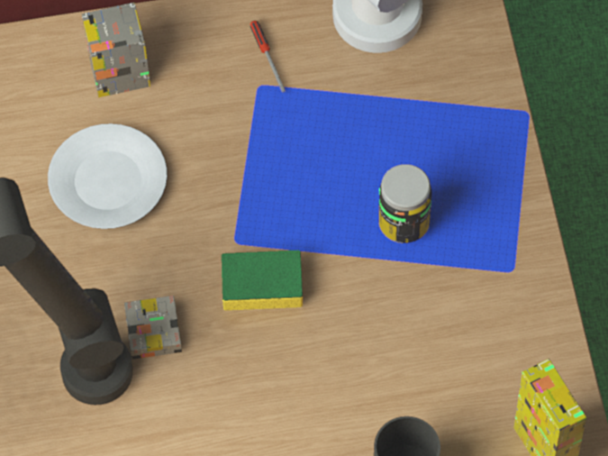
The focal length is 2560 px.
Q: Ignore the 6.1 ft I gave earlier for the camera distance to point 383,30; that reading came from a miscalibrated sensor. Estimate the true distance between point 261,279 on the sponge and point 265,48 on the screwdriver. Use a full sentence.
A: From point 261,279 on the sponge to point 265,48 on the screwdriver it is 1.2 ft.
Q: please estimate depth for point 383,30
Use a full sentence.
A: The depth of point 383,30 is 11.9 ft.
